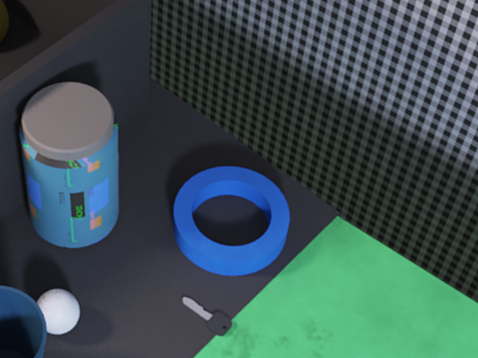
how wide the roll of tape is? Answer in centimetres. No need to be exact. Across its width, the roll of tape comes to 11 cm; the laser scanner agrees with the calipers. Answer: 11 cm
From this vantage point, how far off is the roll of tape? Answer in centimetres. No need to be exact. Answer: 100 cm
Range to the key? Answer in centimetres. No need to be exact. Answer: 98 cm
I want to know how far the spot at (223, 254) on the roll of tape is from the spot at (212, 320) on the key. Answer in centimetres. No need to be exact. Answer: 6 cm
